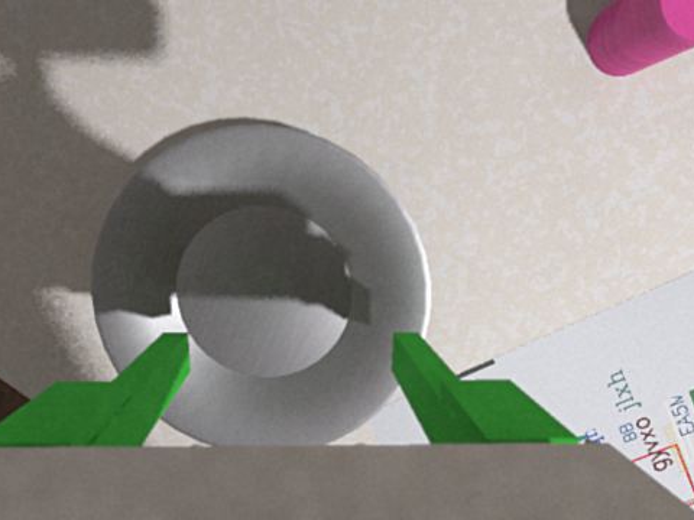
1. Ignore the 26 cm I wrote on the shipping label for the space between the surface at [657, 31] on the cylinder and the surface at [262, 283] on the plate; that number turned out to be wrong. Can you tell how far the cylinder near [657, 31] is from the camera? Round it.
15 cm
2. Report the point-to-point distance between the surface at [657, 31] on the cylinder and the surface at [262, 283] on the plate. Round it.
21 cm
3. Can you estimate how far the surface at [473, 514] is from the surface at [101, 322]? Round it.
19 cm
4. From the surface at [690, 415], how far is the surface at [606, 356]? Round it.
6 cm
